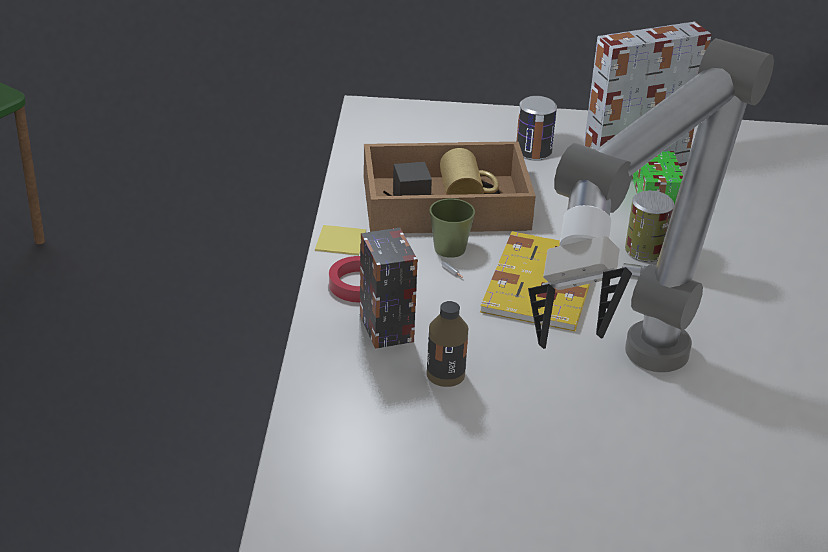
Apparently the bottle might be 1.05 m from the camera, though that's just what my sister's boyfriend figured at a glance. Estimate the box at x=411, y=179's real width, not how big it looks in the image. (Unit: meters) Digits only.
0.07
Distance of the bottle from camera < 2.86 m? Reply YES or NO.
YES.
